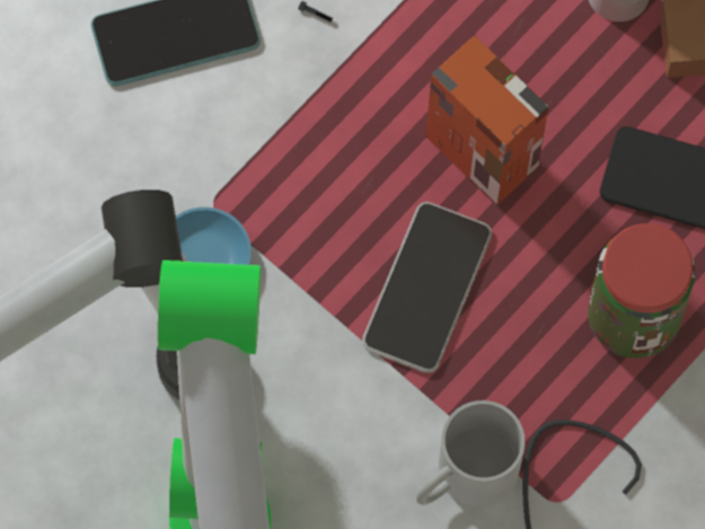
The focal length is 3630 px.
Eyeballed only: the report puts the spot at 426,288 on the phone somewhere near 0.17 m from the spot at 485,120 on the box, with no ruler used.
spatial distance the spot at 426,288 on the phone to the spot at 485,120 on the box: 0.2 m
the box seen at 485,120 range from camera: 3.29 m
